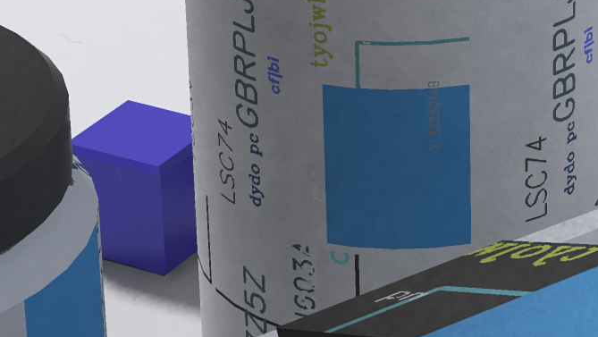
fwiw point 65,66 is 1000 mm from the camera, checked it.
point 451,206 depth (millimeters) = 748
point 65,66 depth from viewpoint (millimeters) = 1000
